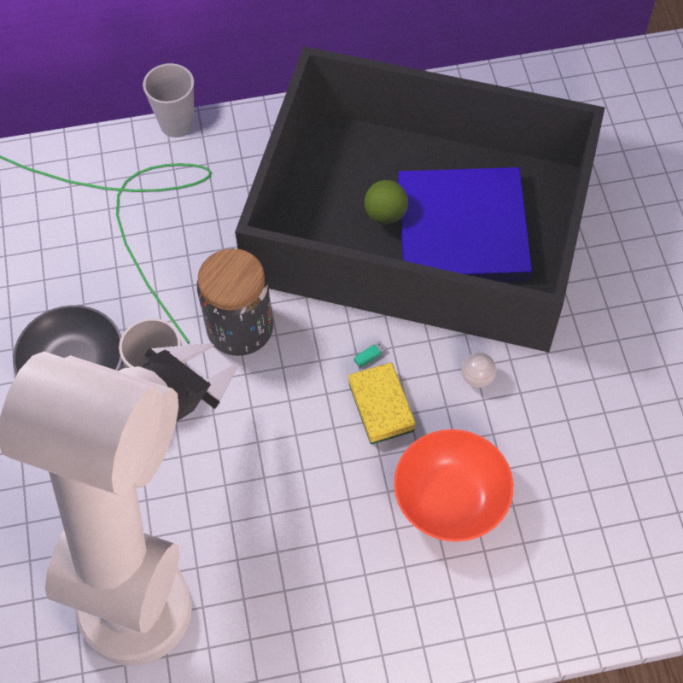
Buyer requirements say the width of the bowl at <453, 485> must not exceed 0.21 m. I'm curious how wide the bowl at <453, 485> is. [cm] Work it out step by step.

Depth ≈ 141.4 cm
Endpoints: (412, 443), (495, 527)
Span in pixels = √((495 − 412)² + (527 − 443)²) = 118 px
Focal length ≈ 1220 px
True span = depth × span in pixels ÷ focal length = 141.4 × 118 ÷ 1220 = 13.7 cm
